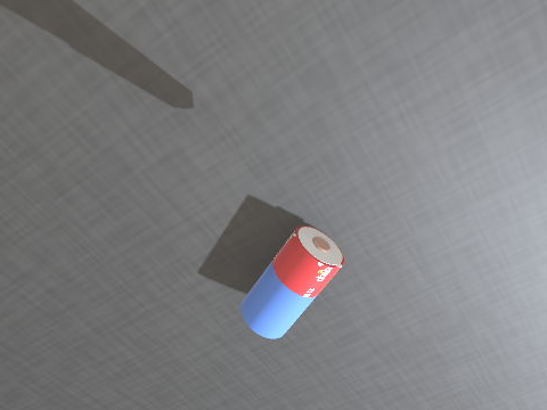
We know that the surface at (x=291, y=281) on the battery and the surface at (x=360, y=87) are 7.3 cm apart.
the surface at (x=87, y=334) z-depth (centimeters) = 20
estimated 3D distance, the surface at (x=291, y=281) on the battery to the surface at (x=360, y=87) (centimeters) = 7.3
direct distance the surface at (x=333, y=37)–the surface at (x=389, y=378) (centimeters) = 16.7
